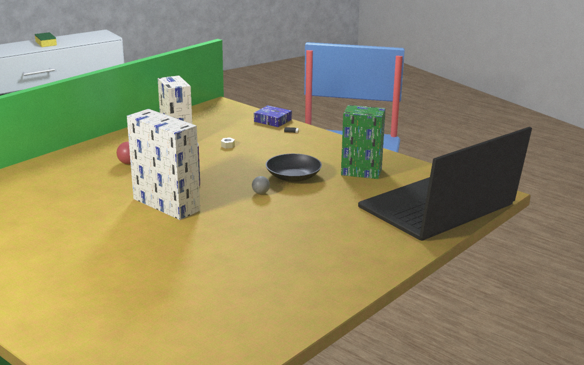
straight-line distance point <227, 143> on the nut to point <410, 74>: 3.98 m
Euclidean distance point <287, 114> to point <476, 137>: 2.73 m
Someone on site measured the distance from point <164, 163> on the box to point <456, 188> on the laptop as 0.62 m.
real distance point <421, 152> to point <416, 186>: 2.72 m
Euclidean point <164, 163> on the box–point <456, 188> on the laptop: 0.62 m
